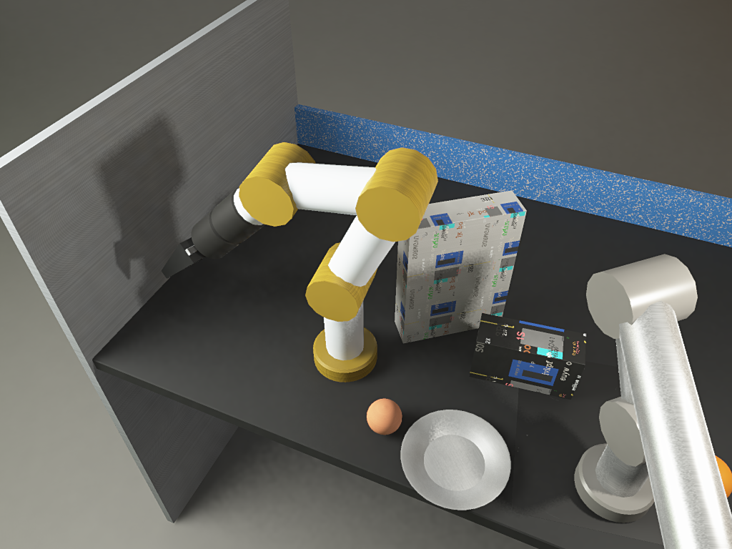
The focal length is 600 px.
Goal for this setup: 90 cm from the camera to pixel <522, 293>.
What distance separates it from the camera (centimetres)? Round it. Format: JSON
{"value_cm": 120}
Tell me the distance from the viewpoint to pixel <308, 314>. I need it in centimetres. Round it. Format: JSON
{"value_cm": 116}
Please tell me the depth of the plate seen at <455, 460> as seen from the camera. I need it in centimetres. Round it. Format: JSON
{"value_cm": 93}
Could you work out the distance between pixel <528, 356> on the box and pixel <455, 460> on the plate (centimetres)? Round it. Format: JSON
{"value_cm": 20}
